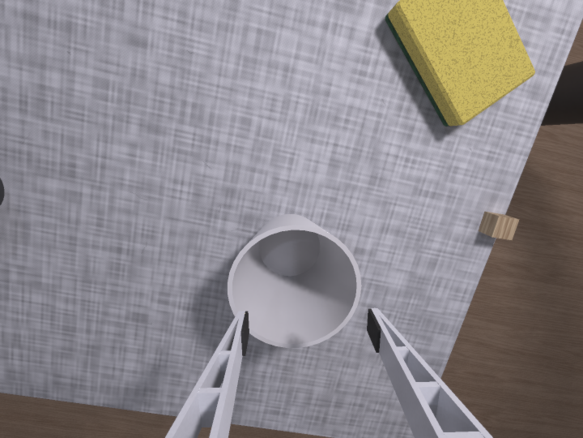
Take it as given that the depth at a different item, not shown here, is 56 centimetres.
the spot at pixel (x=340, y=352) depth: 30.9 centimetres
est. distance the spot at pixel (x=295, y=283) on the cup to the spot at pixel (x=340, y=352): 9.7 centimetres
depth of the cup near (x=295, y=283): 27.1 centimetres
